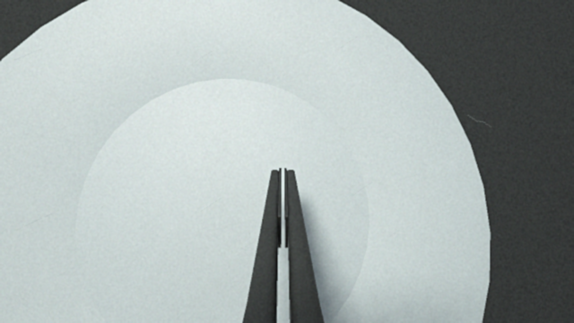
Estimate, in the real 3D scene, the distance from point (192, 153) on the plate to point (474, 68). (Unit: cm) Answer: Just about 15.7cm.
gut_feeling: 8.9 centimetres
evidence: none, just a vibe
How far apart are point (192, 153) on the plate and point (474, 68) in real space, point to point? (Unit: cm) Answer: The distance is about 15.7cm.
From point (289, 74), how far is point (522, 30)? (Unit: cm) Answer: About 14.2cm apart.
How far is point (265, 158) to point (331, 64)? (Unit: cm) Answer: My estimate is 5.6cm.
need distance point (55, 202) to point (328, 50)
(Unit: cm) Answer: 13.8cm or so.
